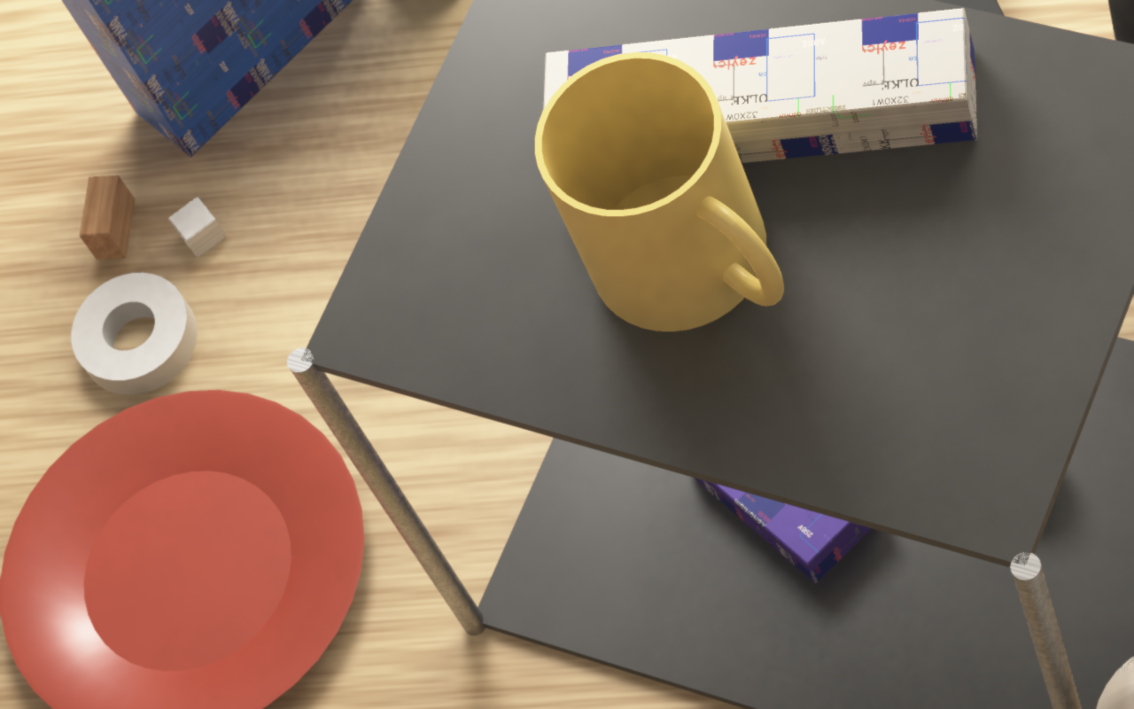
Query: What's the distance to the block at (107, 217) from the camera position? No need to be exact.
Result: 2 m
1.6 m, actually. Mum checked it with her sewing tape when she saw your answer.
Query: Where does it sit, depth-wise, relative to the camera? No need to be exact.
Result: 1.6 m
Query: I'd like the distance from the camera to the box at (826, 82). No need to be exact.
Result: 1.2 m
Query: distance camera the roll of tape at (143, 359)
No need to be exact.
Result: 1.6 m
